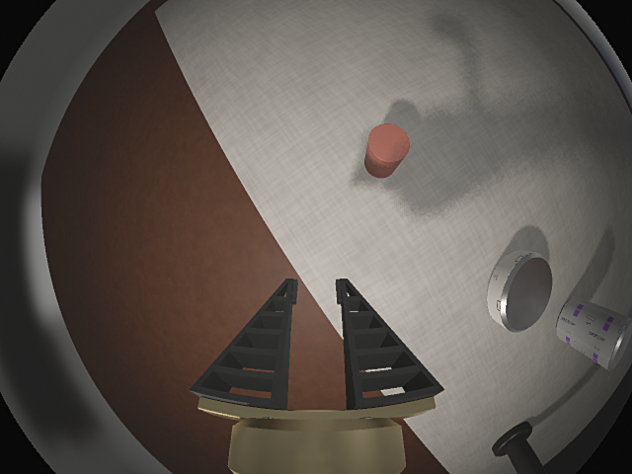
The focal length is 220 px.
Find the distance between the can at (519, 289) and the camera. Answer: Roughly 14 centimeters.
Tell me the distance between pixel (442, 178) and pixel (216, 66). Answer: Somewhere around 31.5 centimeters.
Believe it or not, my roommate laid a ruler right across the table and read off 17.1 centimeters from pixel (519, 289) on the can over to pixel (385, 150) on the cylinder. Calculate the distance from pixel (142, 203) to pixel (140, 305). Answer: 63.4 centimeters
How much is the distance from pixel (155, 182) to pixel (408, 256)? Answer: I get 126.9 centimeters.
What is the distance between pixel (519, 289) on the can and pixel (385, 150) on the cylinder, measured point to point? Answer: It comes to 17.1 centimeters.
